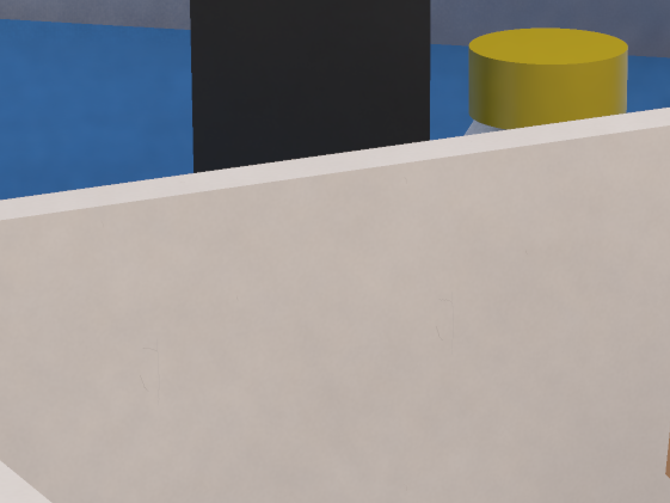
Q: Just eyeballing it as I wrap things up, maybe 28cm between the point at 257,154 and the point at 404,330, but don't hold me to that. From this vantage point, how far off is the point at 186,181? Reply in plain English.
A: Seen from the camera, the point at 186,181 lies at a depth of 55cm.
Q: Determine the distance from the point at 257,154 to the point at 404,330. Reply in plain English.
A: Measured point to point, the point at 257,154 and the point at 404,330 are 21cm apart.
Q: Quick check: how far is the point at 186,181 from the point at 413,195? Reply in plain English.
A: A straight line from the point at 186,181 to the point at 413,195 would be 4cm long.
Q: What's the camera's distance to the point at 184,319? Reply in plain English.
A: Along the camera's viewing axis, the point at 184,319 is 55cm out.
